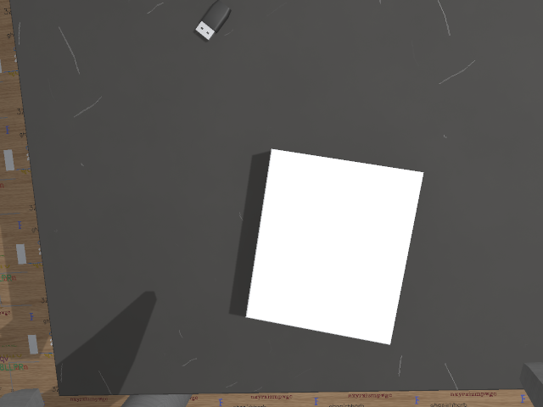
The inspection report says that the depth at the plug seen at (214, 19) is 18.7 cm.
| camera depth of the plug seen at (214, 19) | 18.7 cm |
